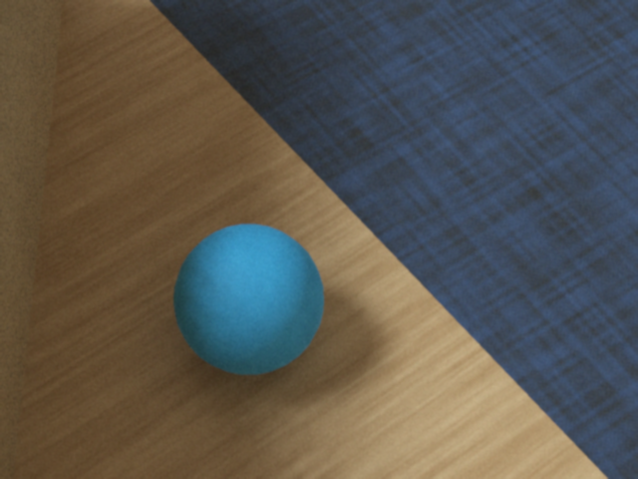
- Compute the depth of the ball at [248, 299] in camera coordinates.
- 55.8 centimetres
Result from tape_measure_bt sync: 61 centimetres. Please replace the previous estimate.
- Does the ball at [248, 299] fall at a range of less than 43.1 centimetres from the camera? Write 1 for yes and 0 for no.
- 0
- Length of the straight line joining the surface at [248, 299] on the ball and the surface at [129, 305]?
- 8.5 centimetres
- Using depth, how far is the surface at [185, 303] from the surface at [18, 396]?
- 8.3 centimetres
